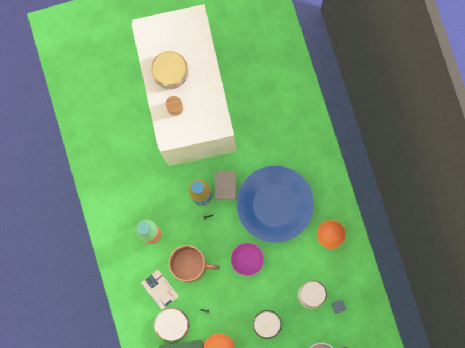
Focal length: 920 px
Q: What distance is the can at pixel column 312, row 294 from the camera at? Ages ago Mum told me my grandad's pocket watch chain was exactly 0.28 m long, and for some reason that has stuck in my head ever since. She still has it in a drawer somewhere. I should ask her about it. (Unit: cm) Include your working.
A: Real size ≈ 6.8 cm
Opposite edges: (298, 294), (326, 294)
Size in the image = 326 - 298 = 28 px
Depth = focal length * real size / size in the image = 920 * 6.8 / 28 = 223.4 cm
